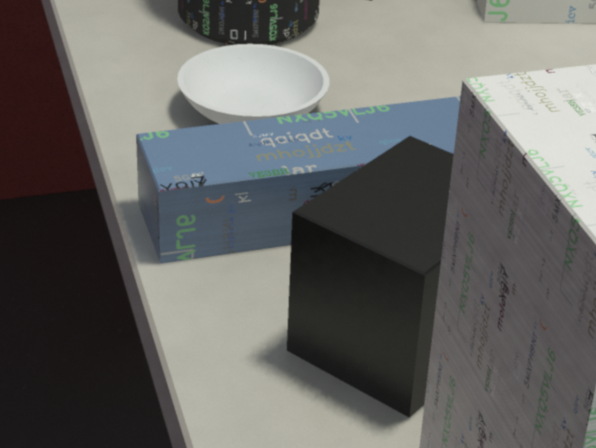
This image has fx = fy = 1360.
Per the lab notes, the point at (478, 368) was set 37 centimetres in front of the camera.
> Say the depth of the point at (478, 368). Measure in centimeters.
37 centimeters
